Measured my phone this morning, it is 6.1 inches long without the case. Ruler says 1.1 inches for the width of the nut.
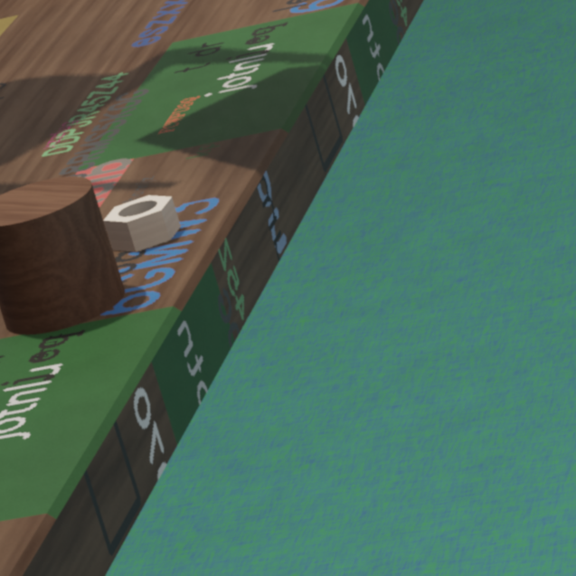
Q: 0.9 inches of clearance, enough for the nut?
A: Nope.
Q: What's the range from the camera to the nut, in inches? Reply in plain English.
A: The distance from the camera to the nut is 53.3 inches.
